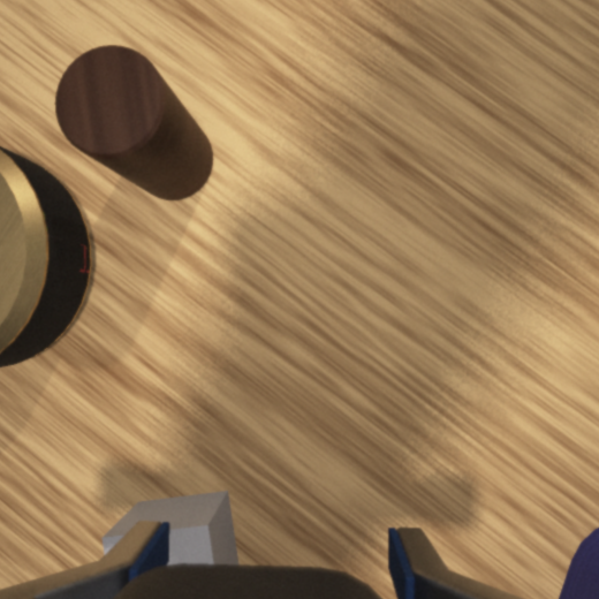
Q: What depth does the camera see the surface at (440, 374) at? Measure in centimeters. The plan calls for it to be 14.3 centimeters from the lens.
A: 16.5 centimeters
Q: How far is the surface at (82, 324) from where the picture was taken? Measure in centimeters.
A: 17.7 centimeters
